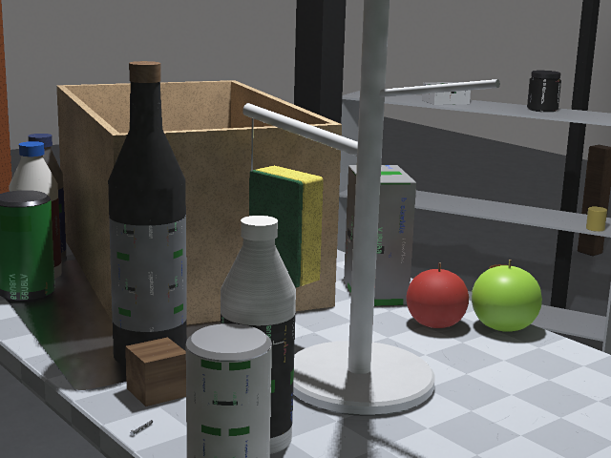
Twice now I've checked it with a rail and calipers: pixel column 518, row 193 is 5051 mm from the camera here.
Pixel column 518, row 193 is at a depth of 5051 mm.
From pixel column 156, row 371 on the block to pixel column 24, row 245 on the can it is 314 mm.
